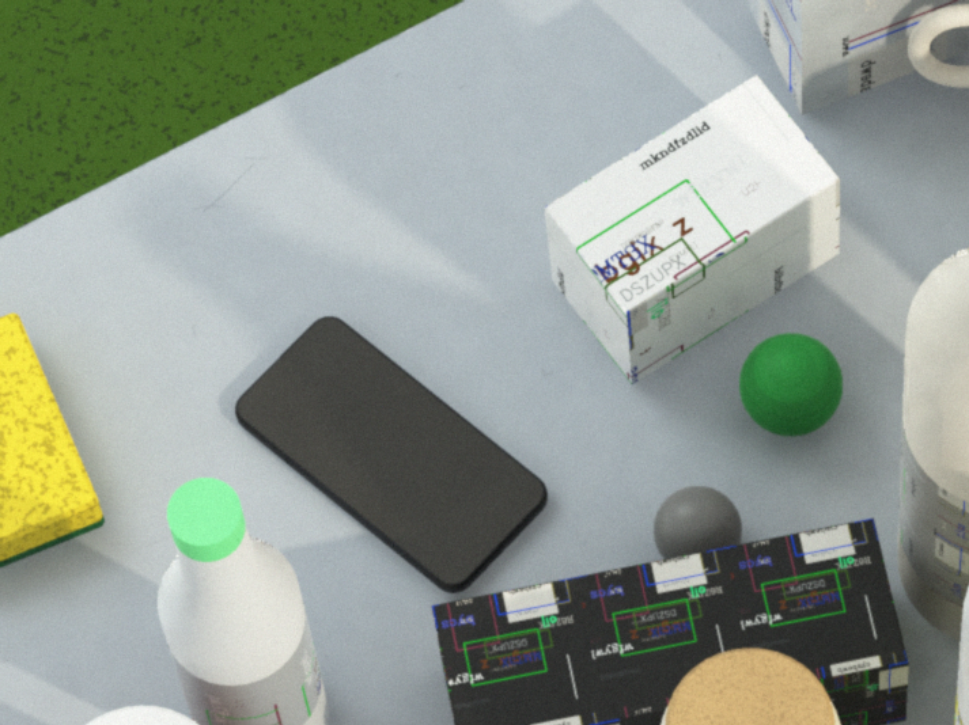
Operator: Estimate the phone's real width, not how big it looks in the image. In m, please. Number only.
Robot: 0.07
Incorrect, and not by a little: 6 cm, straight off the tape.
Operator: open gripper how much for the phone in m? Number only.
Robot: 0.06
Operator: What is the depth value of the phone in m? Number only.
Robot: 2.01
